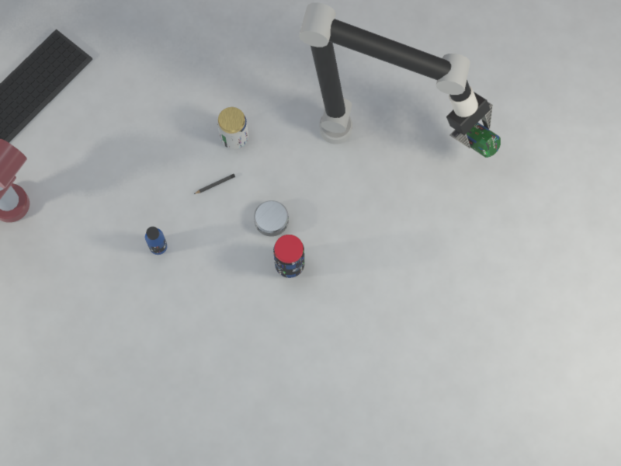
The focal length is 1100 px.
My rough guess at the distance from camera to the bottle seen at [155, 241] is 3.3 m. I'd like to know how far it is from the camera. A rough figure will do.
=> 2.6 m
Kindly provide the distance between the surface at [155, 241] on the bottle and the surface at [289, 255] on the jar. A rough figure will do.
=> 0.3 m
